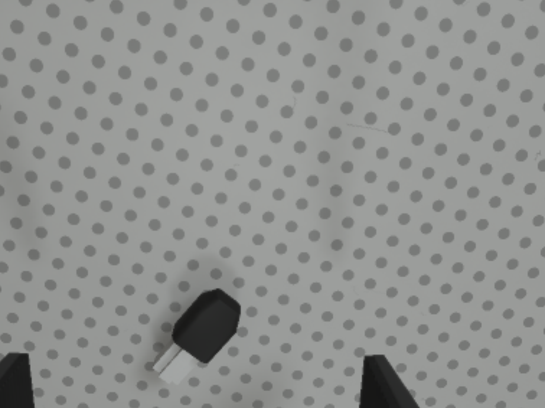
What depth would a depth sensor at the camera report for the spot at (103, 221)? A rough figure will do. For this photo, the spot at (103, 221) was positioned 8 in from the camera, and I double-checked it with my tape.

8 in

